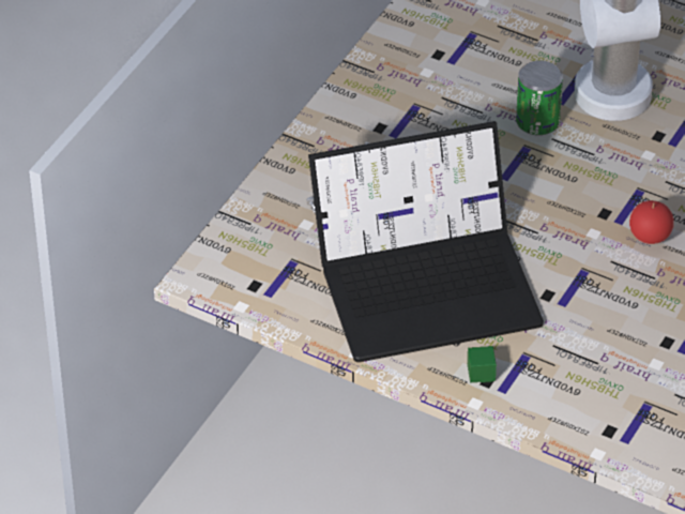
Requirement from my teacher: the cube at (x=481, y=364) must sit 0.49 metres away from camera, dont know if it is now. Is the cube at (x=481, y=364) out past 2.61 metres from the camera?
yep
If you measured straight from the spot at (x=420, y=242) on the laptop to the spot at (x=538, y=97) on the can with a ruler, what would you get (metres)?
0.34 metres
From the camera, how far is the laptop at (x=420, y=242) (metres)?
4.79 metres
